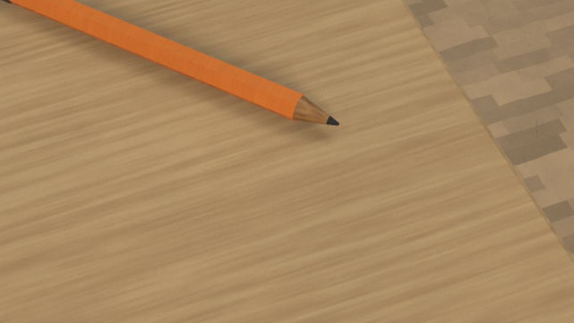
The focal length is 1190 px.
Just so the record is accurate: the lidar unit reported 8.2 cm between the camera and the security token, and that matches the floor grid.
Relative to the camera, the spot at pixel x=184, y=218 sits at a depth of 28.5 cm.
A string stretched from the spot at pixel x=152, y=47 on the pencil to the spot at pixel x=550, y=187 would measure 78.3 cm.
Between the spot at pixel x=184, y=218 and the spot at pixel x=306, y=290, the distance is 3.5 cm.
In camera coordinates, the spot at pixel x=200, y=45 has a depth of 32.1 cm.
